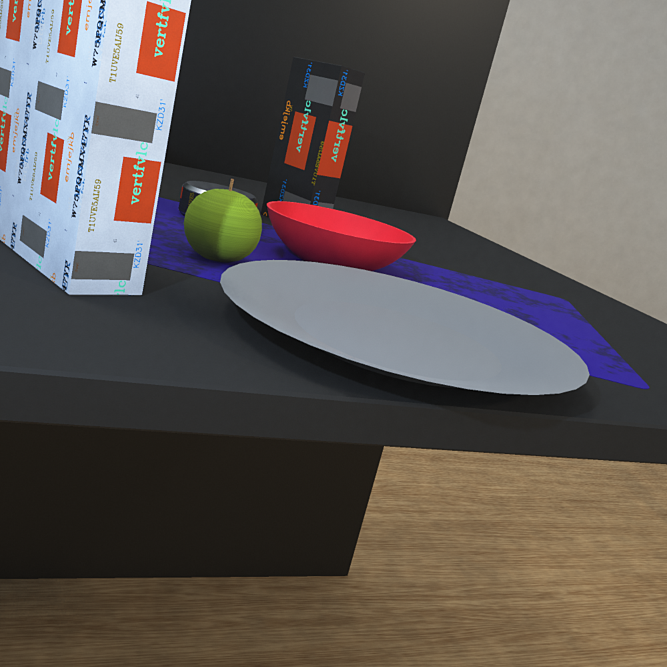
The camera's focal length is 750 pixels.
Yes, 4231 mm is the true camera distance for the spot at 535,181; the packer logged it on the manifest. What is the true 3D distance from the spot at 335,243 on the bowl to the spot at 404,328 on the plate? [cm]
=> 15 cm
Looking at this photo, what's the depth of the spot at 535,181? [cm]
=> That's 423.1 cm.
